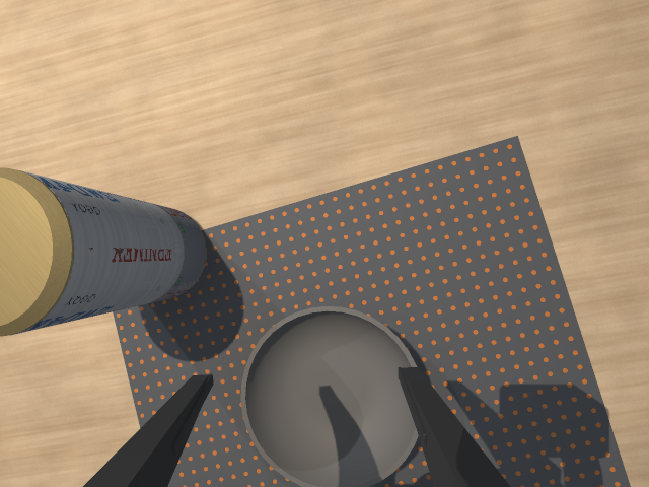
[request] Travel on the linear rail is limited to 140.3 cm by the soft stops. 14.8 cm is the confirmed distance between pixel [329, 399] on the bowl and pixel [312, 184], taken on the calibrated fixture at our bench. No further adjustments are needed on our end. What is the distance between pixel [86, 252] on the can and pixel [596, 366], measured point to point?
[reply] Straight line: 29.1 cm.
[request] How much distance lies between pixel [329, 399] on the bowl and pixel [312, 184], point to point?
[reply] I get 14.8 cm.
